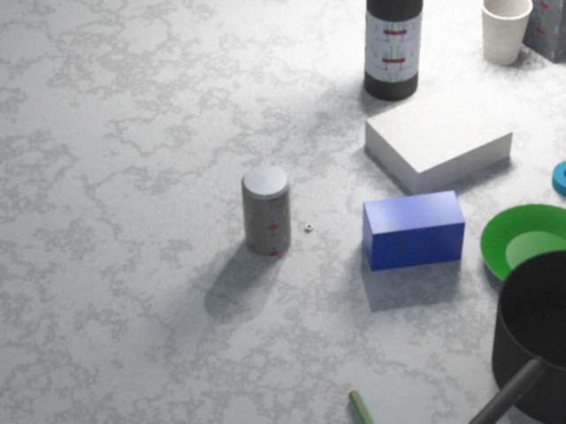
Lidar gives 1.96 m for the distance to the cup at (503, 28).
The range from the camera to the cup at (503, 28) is 1.96 m.
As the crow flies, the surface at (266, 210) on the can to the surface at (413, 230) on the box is 0.2 m.
